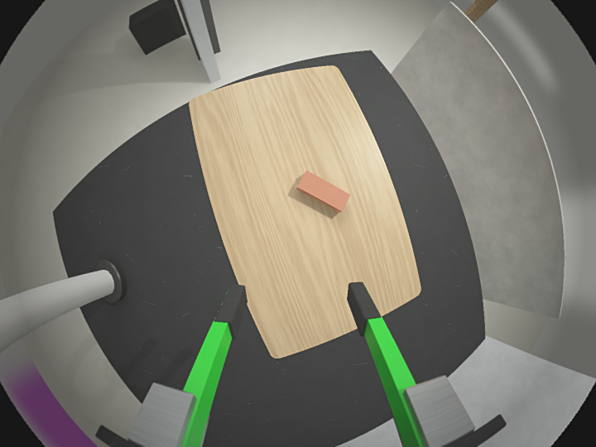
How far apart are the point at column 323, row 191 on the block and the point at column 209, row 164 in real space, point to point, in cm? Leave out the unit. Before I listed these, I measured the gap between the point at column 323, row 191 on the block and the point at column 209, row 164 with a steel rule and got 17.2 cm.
17.2
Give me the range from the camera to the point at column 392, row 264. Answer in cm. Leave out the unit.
31.3
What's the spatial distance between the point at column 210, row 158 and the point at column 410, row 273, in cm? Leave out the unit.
37.4
